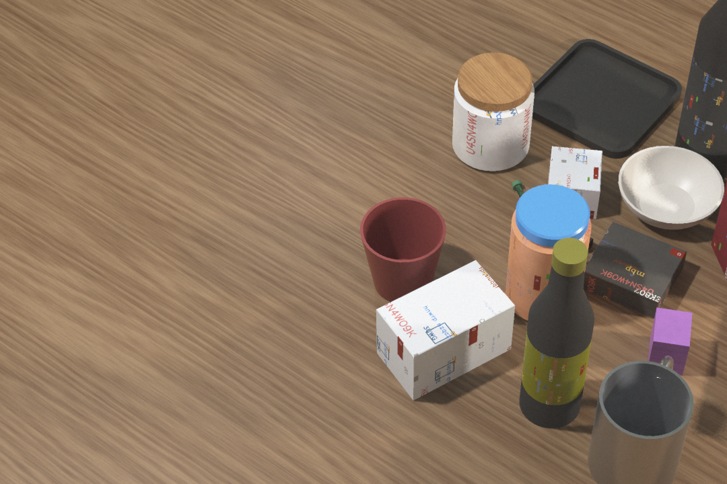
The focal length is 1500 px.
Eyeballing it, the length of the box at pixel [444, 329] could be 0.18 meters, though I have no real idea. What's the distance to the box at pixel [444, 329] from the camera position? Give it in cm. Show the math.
Physical size ≈ 13.8 cm
Endpoints: (383, 360), (506, 296)
Apparent size = √((506 − 383)² + (360 − 296)²) = 139 px
Distance from the camera = focal length × physical size ÷ apparent size = 1500 × 13.8 ÷ 139 = 148.9 cm
